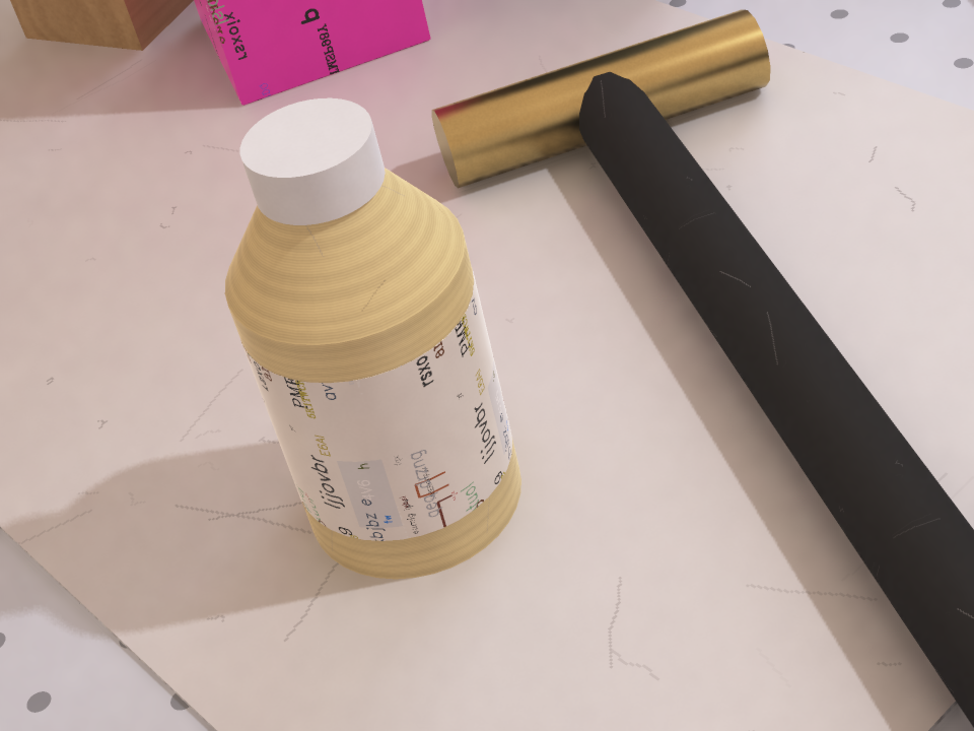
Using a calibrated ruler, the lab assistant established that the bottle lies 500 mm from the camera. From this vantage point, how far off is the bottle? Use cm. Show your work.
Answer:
Depth = 50.0 cm (as stated)
No estimate is needed, so the answer is 50.0 cm.
